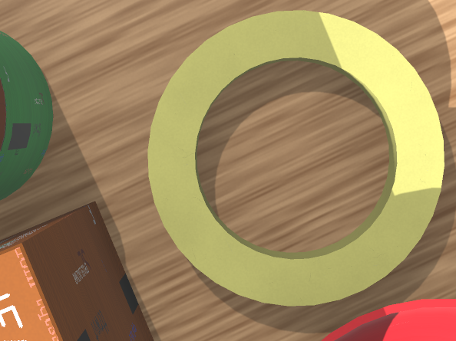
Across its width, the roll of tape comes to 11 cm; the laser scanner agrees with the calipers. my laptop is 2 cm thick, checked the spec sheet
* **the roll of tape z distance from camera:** 47 cm.
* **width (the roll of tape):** 11 cm.
